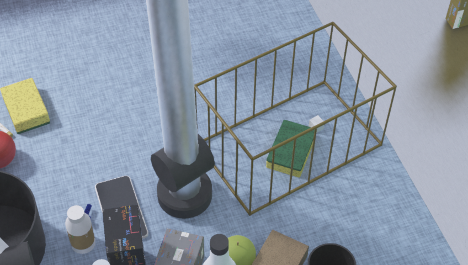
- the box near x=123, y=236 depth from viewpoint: 1.4 m
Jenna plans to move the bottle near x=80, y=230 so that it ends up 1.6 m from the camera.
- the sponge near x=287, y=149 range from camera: 1.7 m
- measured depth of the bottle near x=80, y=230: 1.5 m
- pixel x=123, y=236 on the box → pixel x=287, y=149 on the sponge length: 0.4 m
